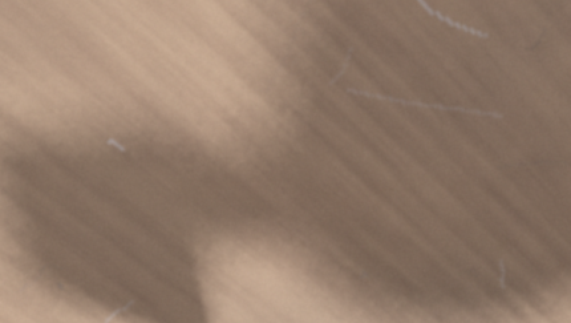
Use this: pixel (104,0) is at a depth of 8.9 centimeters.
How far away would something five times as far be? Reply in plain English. That comes to 44.5 centimeters.
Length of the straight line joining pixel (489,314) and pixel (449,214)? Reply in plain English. I get 2.6 centimeters.
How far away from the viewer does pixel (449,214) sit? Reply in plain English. That's 9.8 centimeters.
